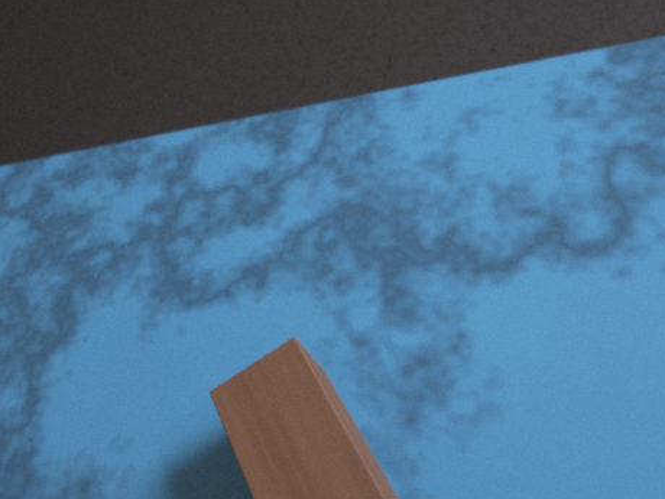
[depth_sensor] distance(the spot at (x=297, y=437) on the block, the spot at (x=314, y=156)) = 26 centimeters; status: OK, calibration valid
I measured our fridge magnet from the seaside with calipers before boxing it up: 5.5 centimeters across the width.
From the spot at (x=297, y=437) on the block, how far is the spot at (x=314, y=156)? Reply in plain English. In the real scene, the spot at (x=297, y=437) on the block and the spot at (x=314, y=156) are separated by 26 centimeters, point to point.
